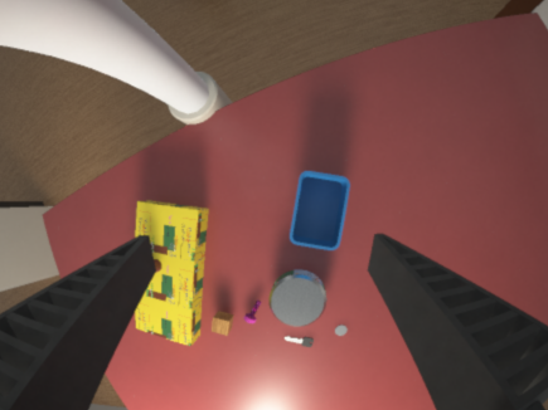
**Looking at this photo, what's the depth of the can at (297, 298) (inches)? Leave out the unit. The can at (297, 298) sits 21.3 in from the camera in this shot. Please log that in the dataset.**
21.3

